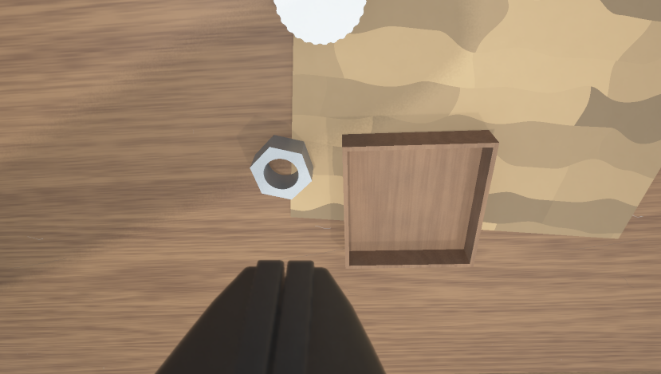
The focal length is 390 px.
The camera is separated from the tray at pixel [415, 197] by 30 cm.
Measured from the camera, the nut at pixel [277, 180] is 28.7 cm away.
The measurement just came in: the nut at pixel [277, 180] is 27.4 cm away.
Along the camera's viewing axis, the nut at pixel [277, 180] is 27.4 cm out.
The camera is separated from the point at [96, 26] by 23.3 cm.
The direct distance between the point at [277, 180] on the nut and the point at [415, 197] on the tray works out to 10.2 cm.
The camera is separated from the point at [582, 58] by 23.5 cm.
